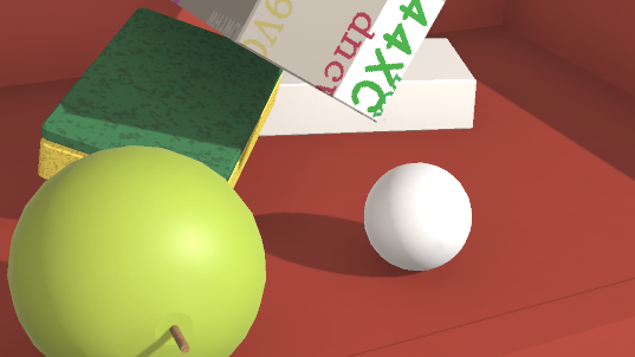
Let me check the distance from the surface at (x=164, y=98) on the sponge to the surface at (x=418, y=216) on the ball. As the crow flies, the surface at (x=164, y=98) on the sponge to the surface at (x=418, y=216) on the ball is 11.9 centimeters.
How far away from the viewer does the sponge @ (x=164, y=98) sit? Seen from the camera, the sponge @ (x=164, y=98) lies at a depth of 38.2 centimeters.
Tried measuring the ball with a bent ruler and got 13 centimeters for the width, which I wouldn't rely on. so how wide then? For the ball, the width is 3.8 centimeters.
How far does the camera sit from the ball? Along the camera's viewing axis, the ball is 33.9 centimeters out.
